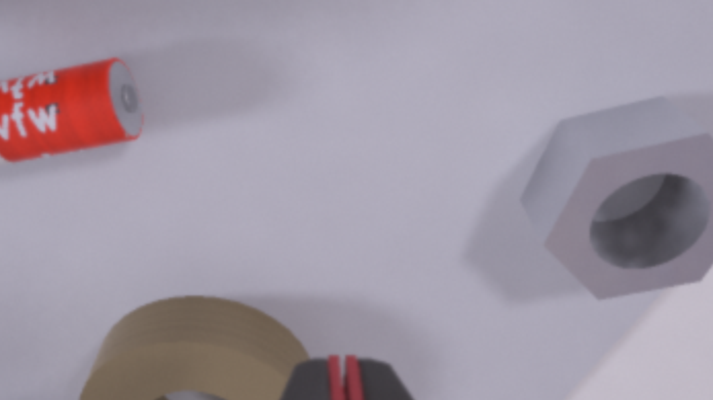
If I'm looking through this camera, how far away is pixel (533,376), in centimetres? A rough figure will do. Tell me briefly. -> 20 cm, roughly.
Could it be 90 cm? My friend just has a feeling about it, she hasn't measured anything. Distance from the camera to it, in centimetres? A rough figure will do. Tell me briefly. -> About 20 cm.
